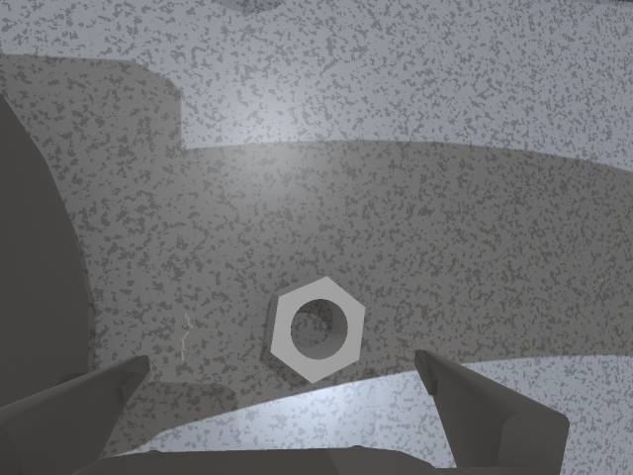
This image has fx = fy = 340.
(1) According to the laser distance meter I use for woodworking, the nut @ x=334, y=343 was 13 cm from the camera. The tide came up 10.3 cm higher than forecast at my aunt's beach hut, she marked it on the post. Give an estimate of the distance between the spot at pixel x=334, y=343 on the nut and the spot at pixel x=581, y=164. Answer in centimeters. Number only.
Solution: 16.6
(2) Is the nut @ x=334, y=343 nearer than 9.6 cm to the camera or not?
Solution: Nope
